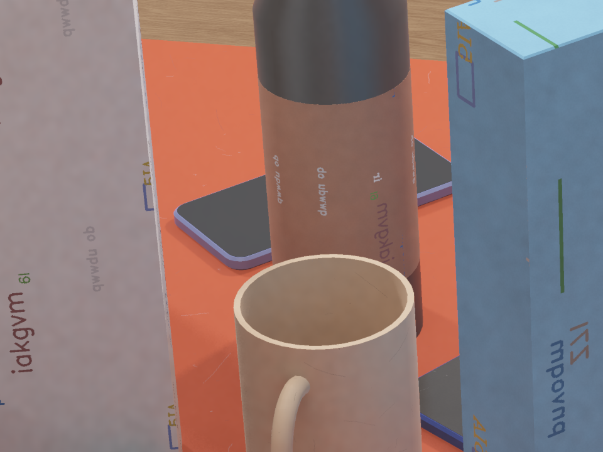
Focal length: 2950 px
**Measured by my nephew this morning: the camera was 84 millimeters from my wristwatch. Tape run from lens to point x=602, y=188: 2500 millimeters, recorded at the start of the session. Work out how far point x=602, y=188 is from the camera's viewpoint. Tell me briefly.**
Depth: 2500 millimeters.

